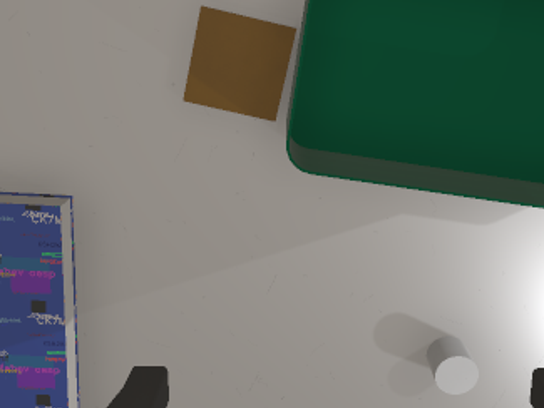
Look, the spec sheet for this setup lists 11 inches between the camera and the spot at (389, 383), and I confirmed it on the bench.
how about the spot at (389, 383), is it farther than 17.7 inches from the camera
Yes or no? No.
